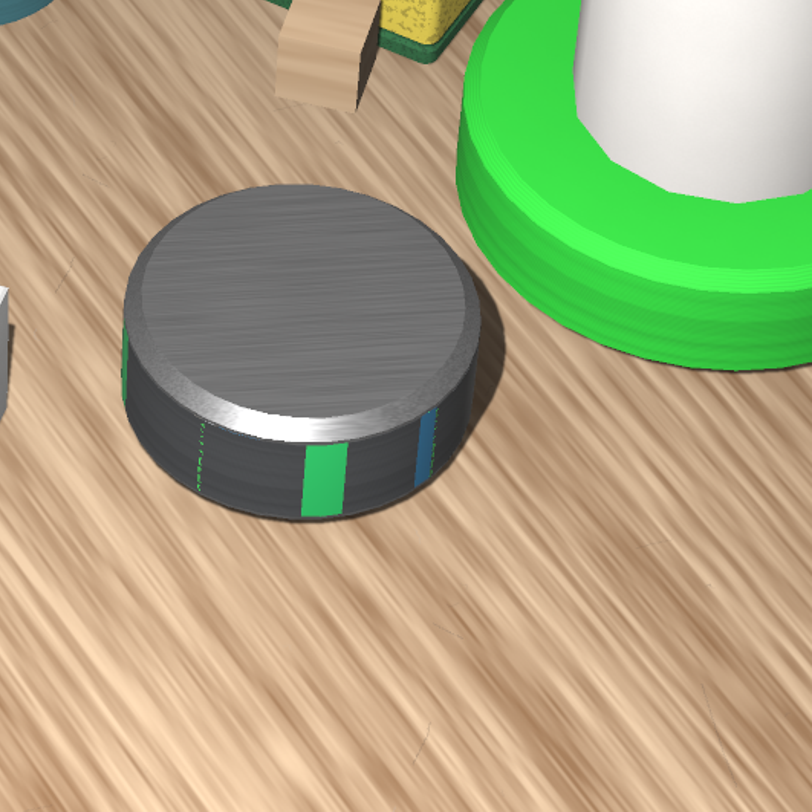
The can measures 0.08 m across.
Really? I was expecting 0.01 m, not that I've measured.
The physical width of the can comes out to 0.08 m.
